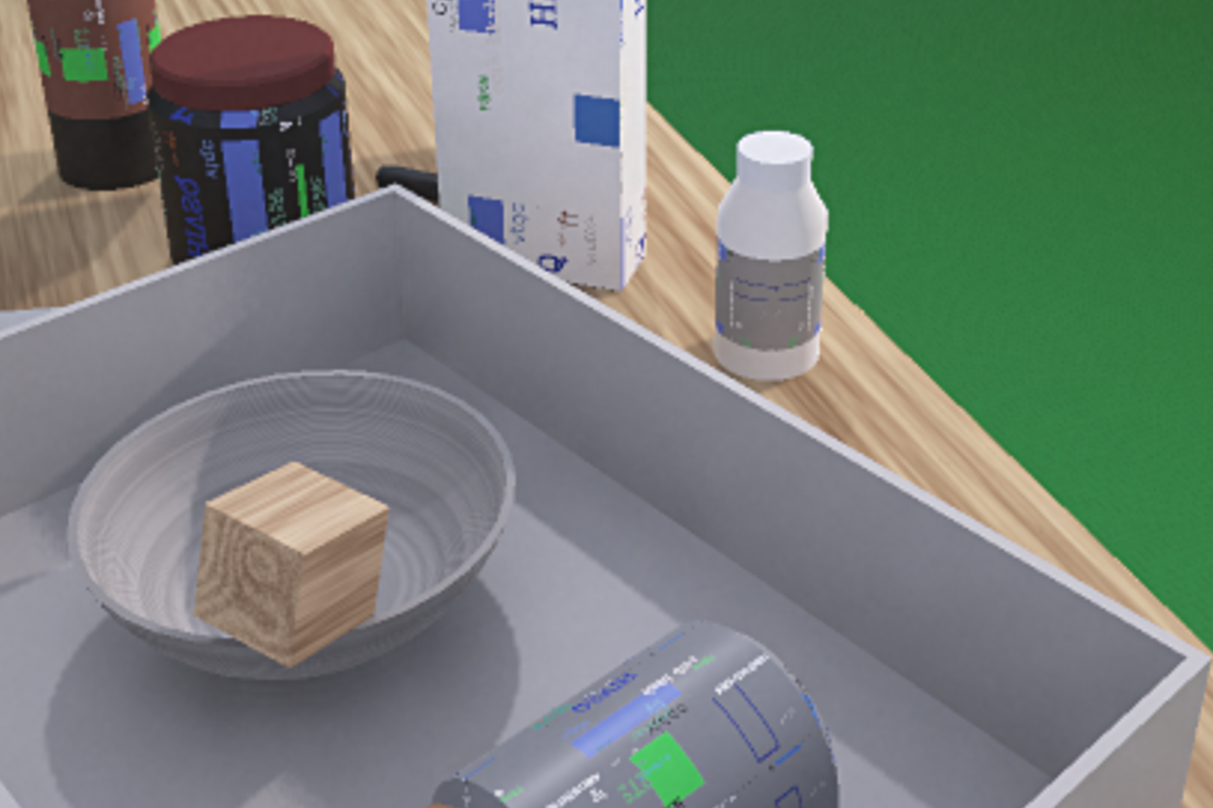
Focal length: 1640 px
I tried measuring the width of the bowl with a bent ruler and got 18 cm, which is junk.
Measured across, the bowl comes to 14 cm.
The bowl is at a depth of 60 cm.
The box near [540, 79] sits 72 cm from the camera.
